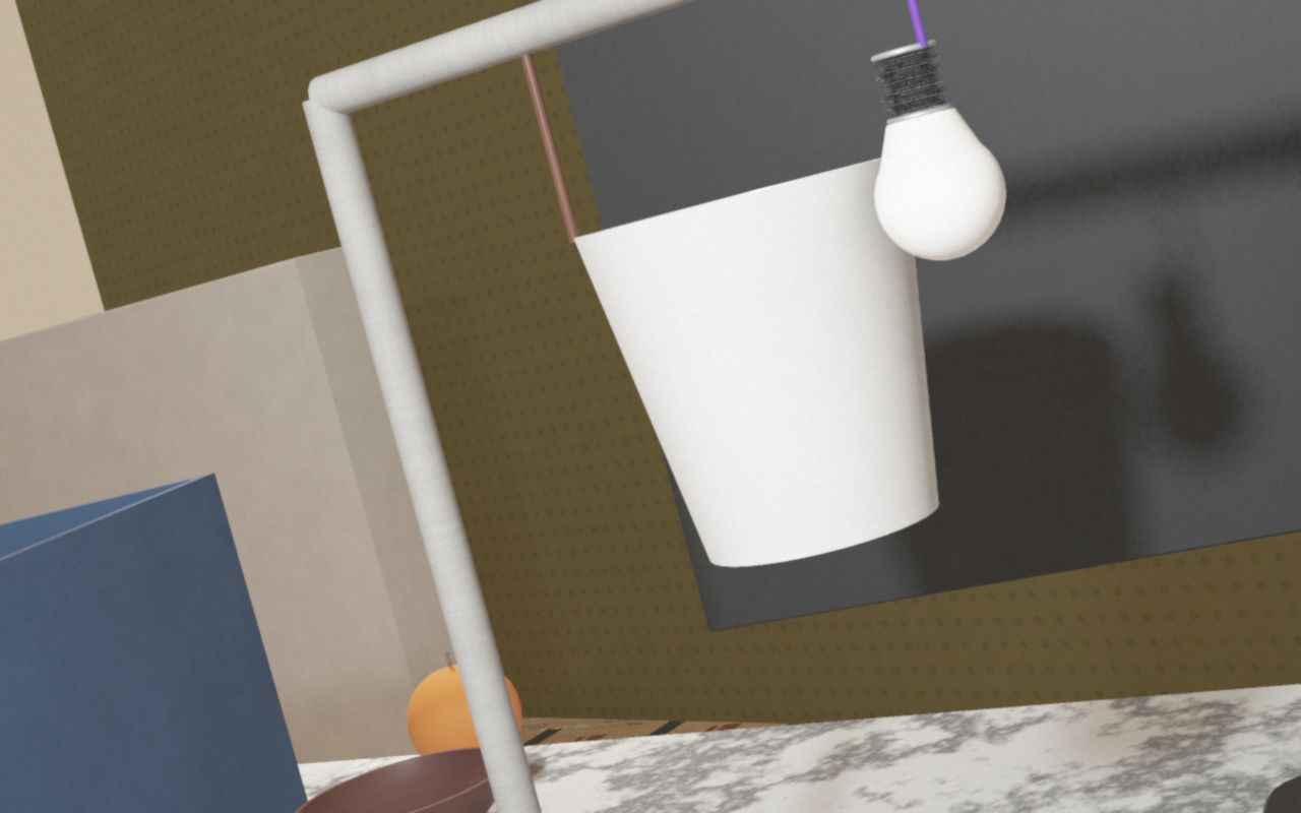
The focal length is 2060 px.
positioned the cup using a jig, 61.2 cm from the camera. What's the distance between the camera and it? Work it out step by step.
Depth: about 61.2 cm (given)
Answer: 61.2 cm
